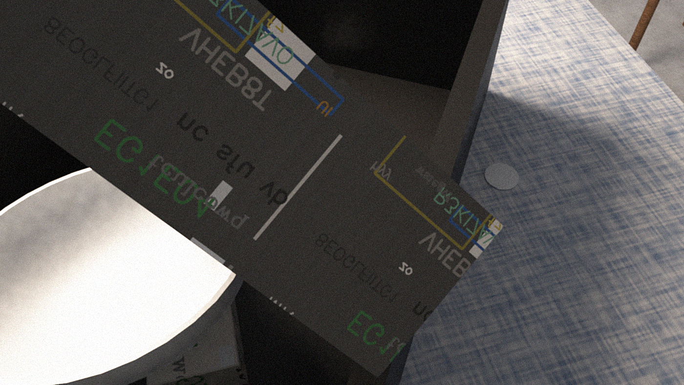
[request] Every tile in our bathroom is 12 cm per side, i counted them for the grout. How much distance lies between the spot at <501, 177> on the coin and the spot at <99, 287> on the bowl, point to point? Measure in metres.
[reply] 0.285 metres
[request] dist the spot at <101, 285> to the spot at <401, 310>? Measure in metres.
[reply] 0.228 metres
